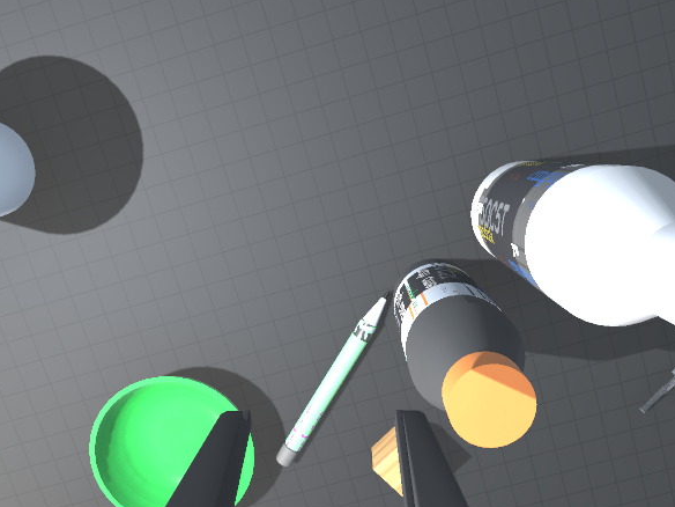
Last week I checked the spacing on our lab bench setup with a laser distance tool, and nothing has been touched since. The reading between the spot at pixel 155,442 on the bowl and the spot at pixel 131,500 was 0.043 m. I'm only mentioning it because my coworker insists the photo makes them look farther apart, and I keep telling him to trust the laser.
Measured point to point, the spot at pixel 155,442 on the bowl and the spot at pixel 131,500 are 0.043 m apart.
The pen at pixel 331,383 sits 0.44 m from the camera.
